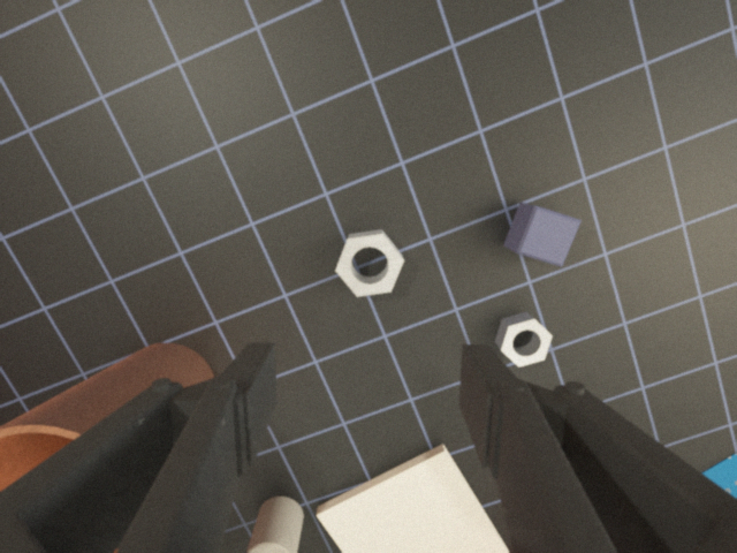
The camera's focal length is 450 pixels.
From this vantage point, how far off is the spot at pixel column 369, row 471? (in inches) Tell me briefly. Approximately 11.6 inches.
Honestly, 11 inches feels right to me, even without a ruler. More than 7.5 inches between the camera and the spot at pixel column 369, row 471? yes
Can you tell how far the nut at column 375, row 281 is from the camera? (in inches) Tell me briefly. The depth is 9.8 inches.
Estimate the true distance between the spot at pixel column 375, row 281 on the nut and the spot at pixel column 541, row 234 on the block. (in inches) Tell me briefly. Roughly 3.5 inches in a straight line.
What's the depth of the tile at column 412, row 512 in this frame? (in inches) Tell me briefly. That's 11.5 inches.
